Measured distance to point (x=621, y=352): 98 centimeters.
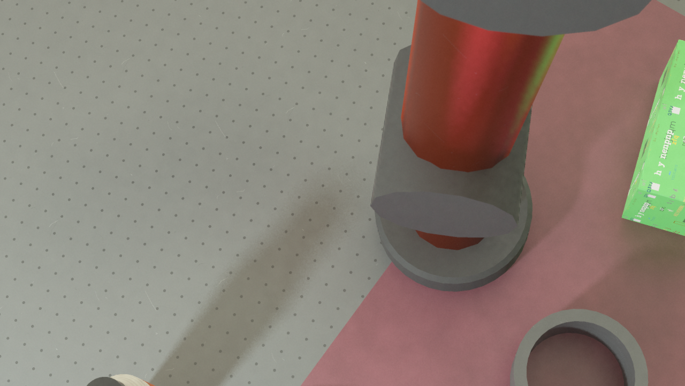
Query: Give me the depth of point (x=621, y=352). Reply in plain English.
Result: The answer is 98 centimeters.
